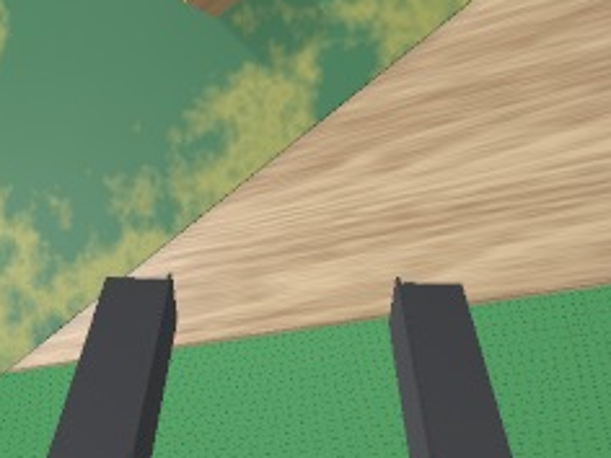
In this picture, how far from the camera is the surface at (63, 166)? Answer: 30.2 cm
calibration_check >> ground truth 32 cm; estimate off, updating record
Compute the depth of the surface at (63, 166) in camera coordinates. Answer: 32 cm
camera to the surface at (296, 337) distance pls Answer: 116.6 cm
